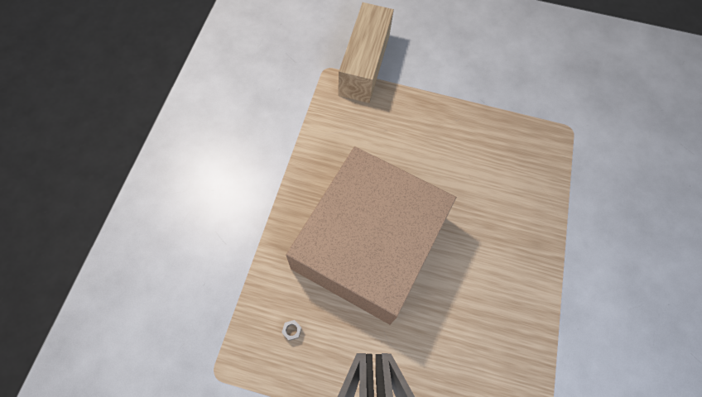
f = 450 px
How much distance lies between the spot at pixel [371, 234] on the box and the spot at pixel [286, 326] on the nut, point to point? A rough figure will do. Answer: Around 12 centimetres.
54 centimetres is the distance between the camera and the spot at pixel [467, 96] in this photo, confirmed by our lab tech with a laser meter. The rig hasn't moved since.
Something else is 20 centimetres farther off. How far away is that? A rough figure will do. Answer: 74 centimetres.
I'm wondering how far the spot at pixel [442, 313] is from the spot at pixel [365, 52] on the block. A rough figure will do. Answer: Around 29 centimetres.
